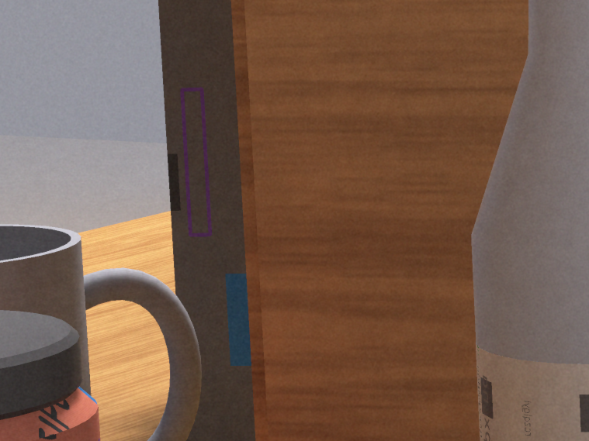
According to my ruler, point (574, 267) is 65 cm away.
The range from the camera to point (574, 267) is 65 cm.
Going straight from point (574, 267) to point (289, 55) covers 20 cm.
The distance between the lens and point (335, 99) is 83 cm.
